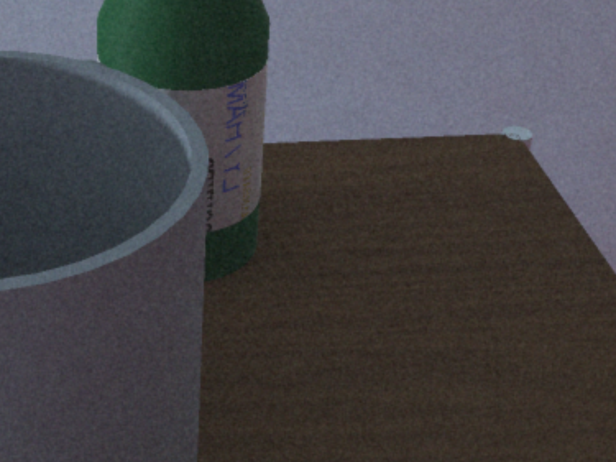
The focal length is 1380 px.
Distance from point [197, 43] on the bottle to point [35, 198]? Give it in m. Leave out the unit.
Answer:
0.055
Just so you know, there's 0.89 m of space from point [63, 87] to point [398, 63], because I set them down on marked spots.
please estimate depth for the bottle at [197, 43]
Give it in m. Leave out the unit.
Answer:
0.319
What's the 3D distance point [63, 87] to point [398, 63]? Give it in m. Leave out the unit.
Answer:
0.89
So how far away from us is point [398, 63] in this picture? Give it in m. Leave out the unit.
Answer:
1.152
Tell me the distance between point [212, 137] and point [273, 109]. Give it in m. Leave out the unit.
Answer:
0.811
